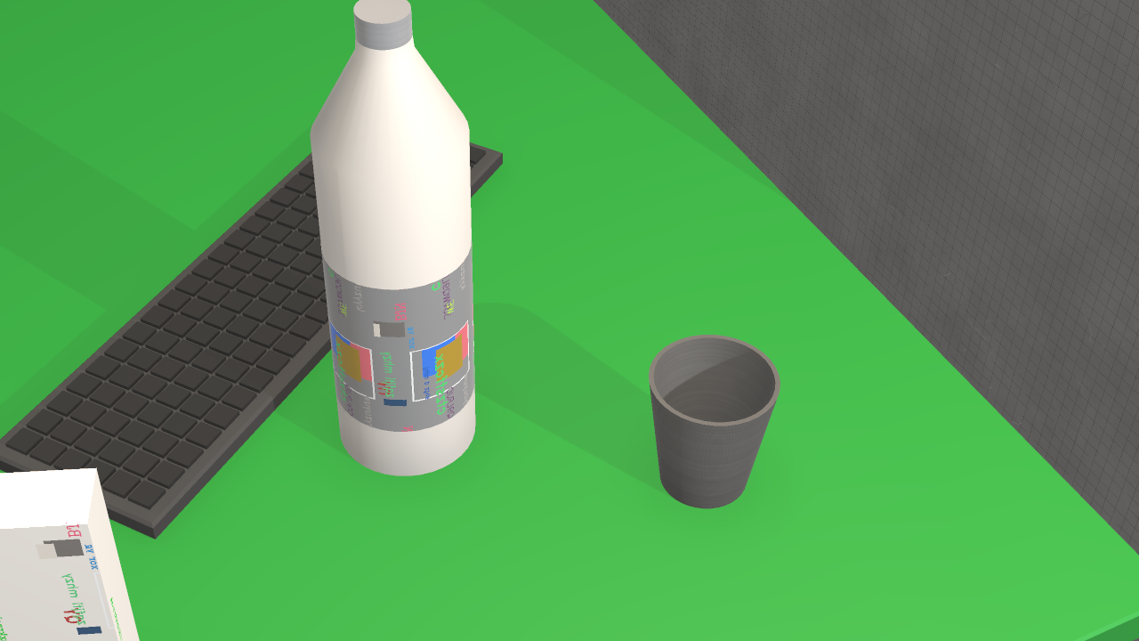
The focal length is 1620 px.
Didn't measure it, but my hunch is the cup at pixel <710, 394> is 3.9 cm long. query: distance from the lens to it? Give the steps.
Actual size: about 10.5 cm
Opposite edges: (709, 334), (728, 503)
Size in the image = sqrt((728 - 709)^2 + (503 - 334)^2) = 170 px
Distance = focal length * actual size / size in the image = 1620 * 10.5 / 170 = 100.1 cm
